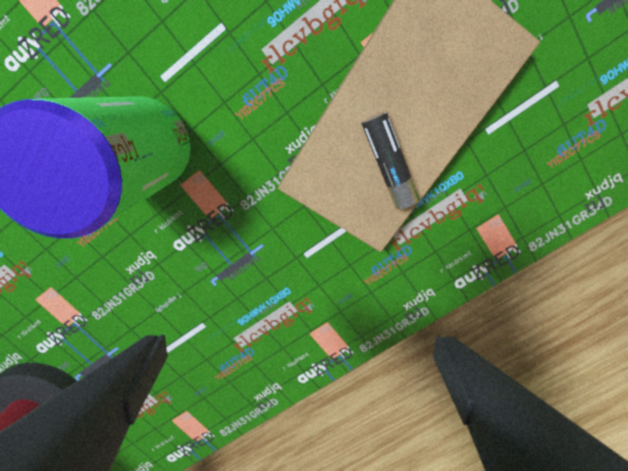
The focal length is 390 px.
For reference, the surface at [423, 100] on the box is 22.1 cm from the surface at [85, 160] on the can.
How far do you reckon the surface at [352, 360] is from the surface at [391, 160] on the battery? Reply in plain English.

Measured in 3D, the distance from the surface at [391, 160] on the battery to the surface at [352, 360] is 21.5 cm.

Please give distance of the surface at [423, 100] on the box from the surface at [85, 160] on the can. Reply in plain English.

Measured point to point, the surface at [423, 100] on the box and the surface at [85, 160] on the can are 22.1 cm apart.

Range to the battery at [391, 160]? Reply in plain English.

The distance between the lens and the battery at [391, 160] is 27.7 cm.

